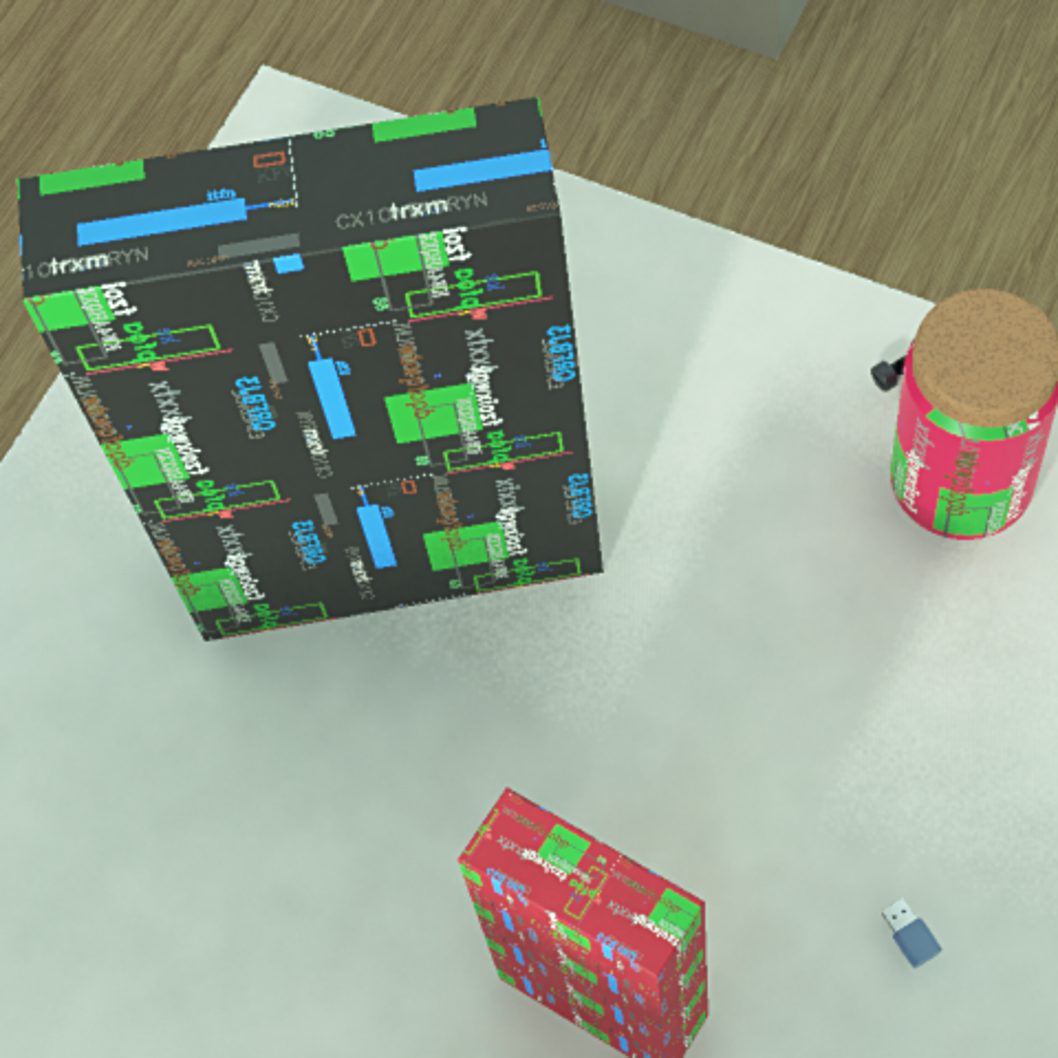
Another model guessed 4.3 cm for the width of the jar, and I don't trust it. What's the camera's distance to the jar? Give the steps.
Physical size ≈ 7.0 cm
Edges: (900, 399), (1049, 429)
Apparent size = √((1049 - 900)² + (429 - 399)²) = 152 px
Focal length ≈ 2170 px
Distance from the camera = focal length · physical size / apparent size = 2170 · 7.0 / 152 = 99.9 cm
